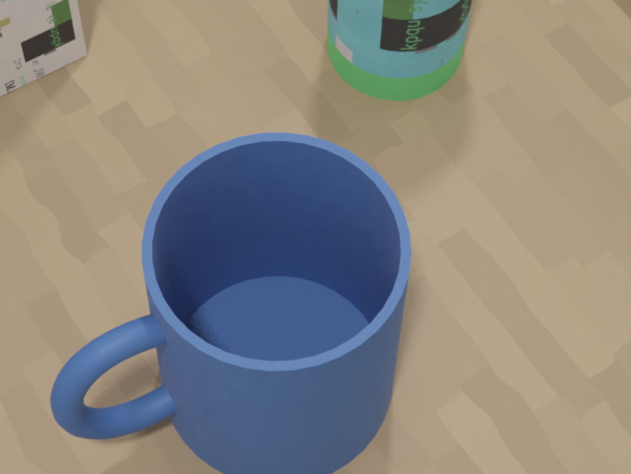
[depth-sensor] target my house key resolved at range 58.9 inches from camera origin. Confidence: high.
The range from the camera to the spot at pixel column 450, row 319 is 22.4 inches.
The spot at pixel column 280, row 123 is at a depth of 23.9 inches.
